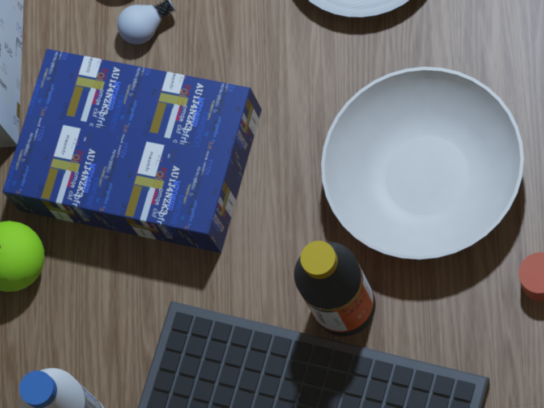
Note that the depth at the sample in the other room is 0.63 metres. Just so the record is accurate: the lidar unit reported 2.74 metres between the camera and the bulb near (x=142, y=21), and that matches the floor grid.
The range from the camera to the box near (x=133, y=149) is 2.66 metres.
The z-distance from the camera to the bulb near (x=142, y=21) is 2.74 metres.
